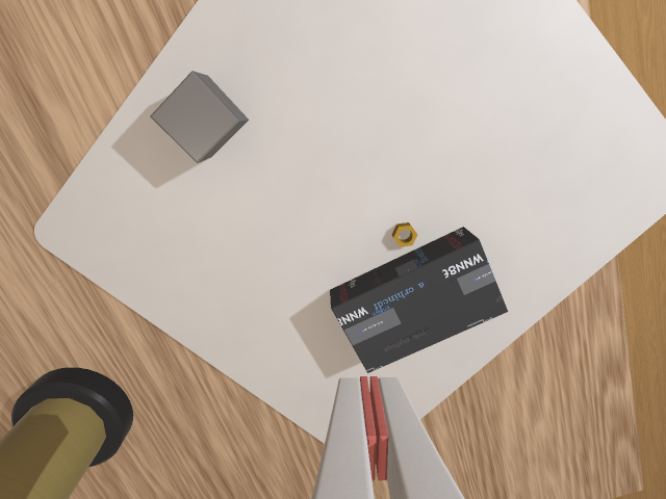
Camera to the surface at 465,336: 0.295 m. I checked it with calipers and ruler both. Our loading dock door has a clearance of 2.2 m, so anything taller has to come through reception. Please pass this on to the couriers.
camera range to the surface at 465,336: 0.295 m.
